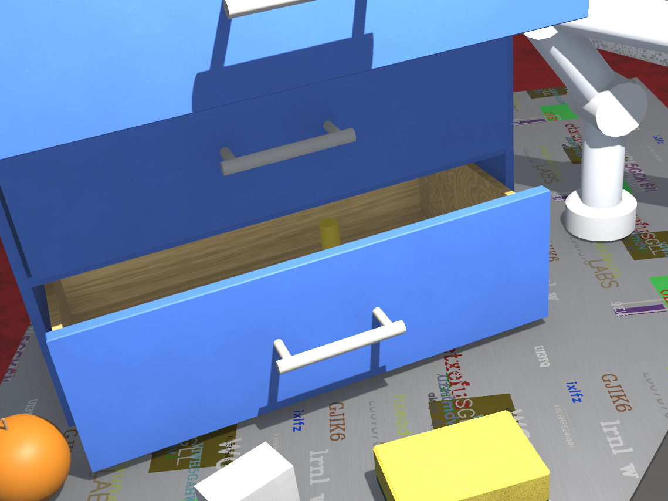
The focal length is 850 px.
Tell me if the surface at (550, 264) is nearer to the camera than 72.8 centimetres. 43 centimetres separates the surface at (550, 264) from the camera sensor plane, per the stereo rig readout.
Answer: yes
